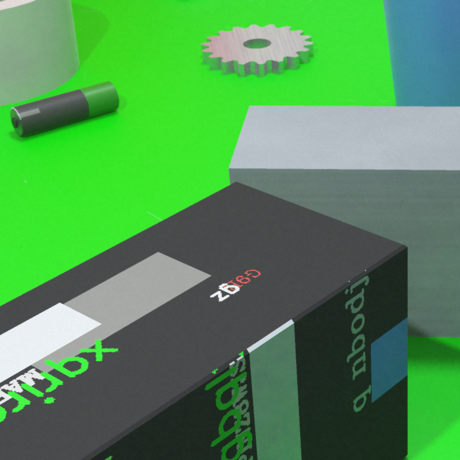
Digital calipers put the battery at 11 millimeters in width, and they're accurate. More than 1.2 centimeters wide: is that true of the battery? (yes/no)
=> No.
